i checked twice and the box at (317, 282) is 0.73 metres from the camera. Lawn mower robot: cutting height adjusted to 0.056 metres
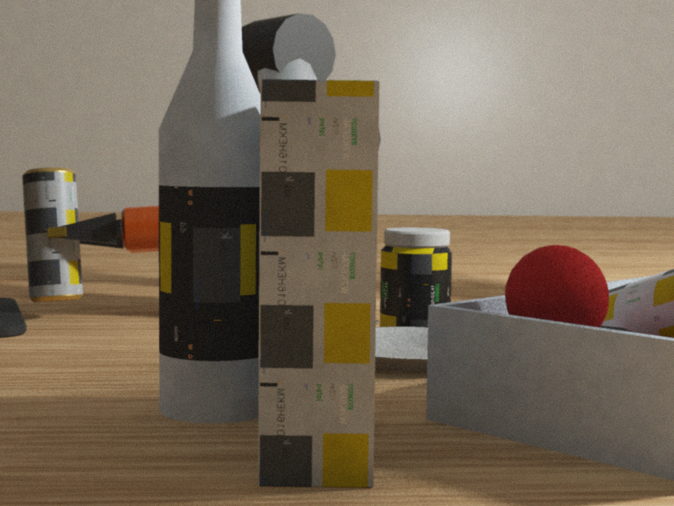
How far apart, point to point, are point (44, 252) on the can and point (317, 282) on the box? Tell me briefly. Straight line: 0.809 metres.
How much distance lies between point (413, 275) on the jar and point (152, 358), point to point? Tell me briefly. 0.343 metres
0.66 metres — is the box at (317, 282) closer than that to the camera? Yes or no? No.
